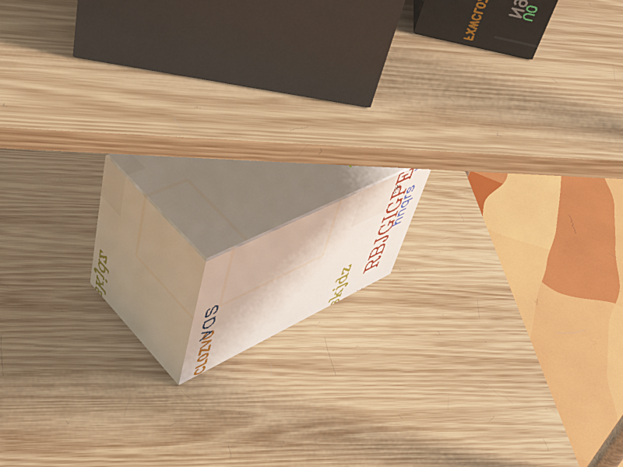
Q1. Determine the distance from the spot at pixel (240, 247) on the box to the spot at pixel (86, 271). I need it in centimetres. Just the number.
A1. 10.8

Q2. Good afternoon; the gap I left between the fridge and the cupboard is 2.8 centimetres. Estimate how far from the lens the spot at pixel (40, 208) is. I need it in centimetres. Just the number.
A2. 53

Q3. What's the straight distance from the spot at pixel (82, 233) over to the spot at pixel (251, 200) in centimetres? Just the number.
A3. 11.2

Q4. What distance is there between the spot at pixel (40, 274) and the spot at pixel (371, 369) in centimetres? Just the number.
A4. 15.4

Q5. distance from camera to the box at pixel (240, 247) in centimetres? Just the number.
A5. 43.2

